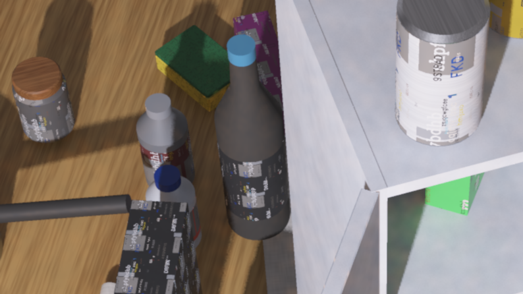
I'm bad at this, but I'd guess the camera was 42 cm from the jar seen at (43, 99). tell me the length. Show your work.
Distance ≈ 196.3 cm
Endpoints: (32, 57), (53, 142)
Size in pixels = sqrt((53 - 32)^2 + (142 - 57)^2) = 88 px
Focal length ≈ 1600 px
Real size = distance * size in pixels / focal length = 196.3 * 88 / 1600 = 10.8 cm
